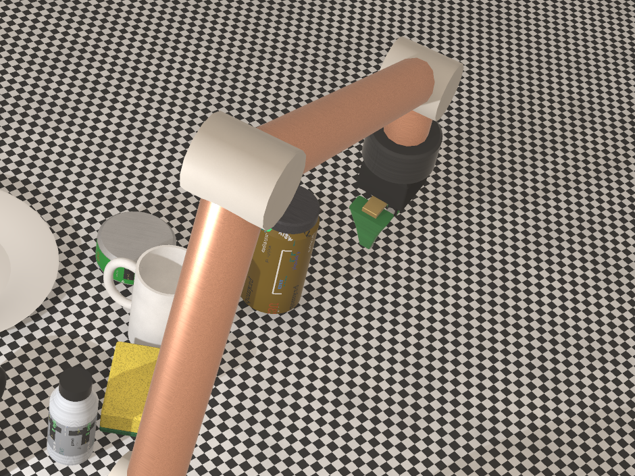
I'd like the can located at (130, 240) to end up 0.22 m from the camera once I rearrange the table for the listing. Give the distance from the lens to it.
About 1.49 m.
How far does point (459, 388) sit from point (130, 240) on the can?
Straight line: 0.38 m.
